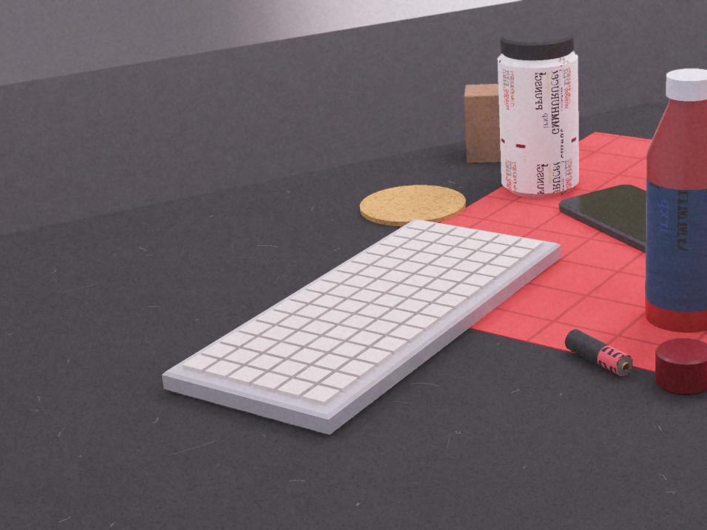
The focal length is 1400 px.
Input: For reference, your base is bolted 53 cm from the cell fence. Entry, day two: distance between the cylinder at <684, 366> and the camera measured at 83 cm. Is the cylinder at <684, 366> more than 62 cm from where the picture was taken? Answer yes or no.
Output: yes
